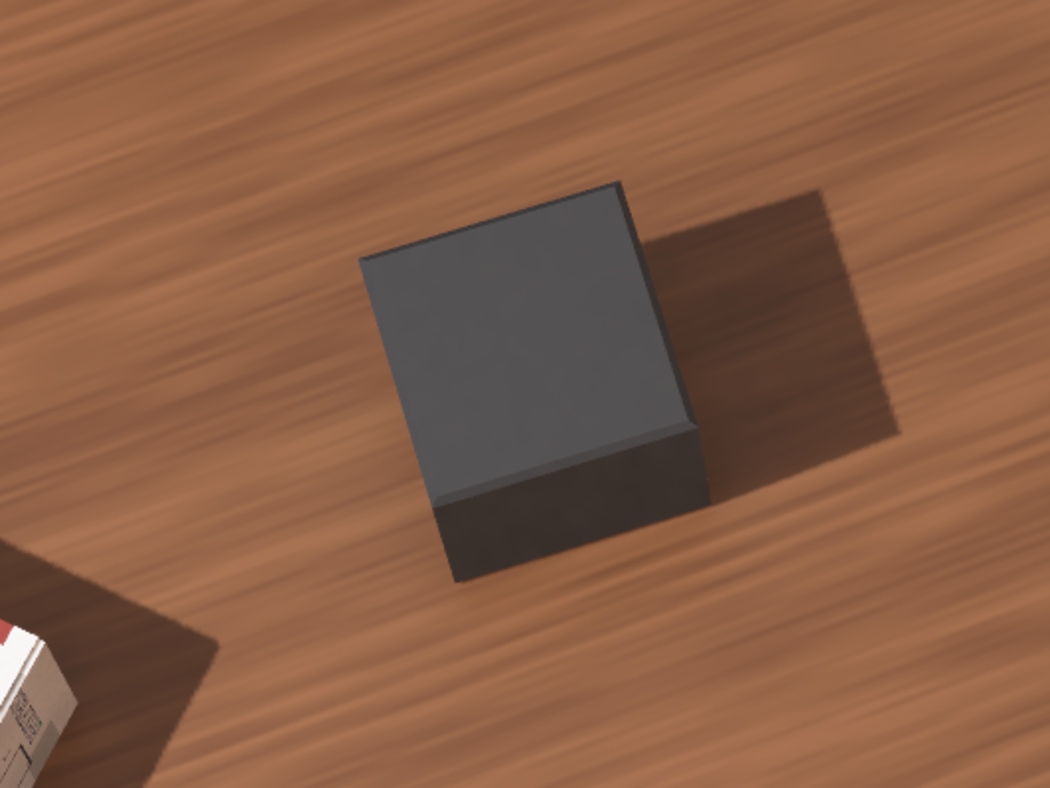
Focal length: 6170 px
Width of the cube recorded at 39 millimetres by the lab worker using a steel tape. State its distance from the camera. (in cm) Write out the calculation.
Actual size ≈ 3.9 cm (as stated)
Edge pixels: (407, 420), (670, 341)
Size in pixels = √((670 - 407)² + (420 - 341)²) = 275 px
Distance = focal length · actual size / size in pixels = 6170 · 3.9 / 275 = 87.5 cm
